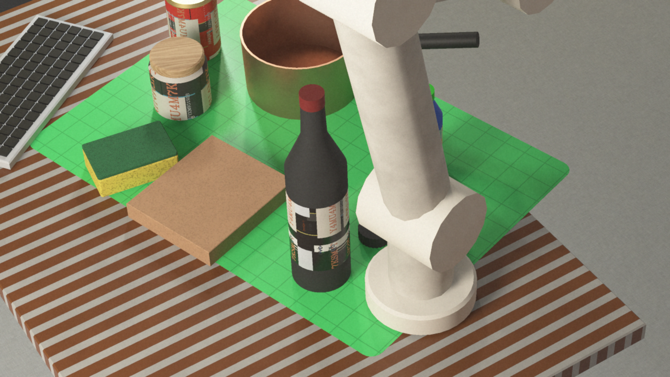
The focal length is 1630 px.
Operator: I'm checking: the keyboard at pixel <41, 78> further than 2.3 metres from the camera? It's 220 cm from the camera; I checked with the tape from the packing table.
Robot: Nope.
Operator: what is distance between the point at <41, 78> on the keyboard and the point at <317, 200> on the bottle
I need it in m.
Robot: Approx. 0.56 metres.
